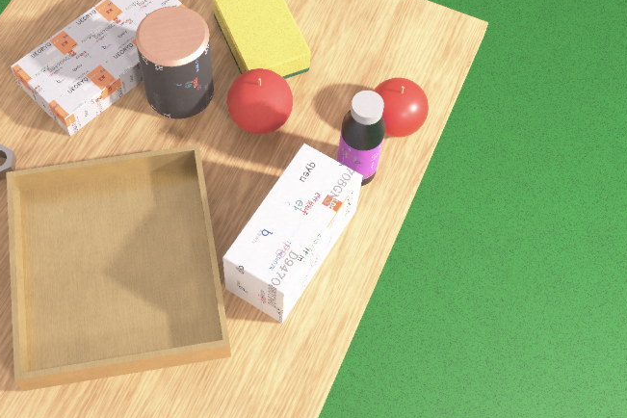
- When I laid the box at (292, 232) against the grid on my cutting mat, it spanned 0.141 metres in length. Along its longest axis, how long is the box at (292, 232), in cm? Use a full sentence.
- The true length of the box at (292, 232), not its pixel size, is 14.1 centimetres.
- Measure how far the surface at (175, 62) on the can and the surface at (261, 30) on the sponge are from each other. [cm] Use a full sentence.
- The direct distance between the surface at (175, 62) on the can and the surface at (261, 30) on the sponge works out to 12.9 centimetres.
